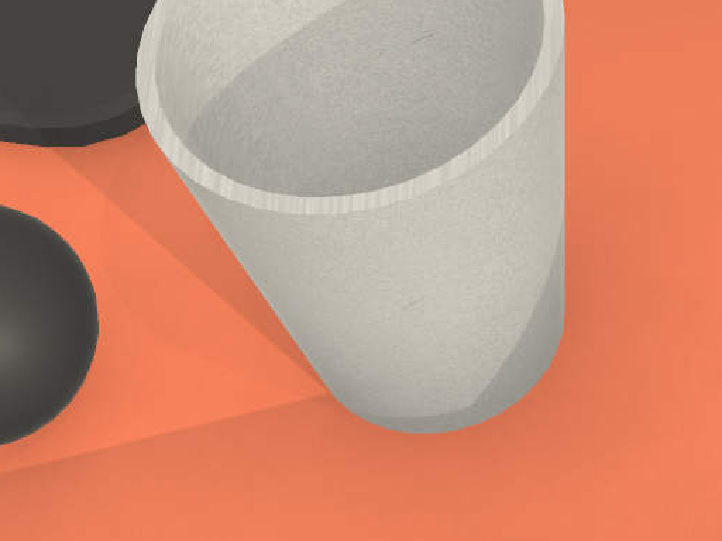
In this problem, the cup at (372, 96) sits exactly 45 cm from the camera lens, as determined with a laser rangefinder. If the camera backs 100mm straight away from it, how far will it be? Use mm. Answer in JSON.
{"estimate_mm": 550}
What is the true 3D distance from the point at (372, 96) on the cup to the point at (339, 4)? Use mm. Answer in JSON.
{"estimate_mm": 27}
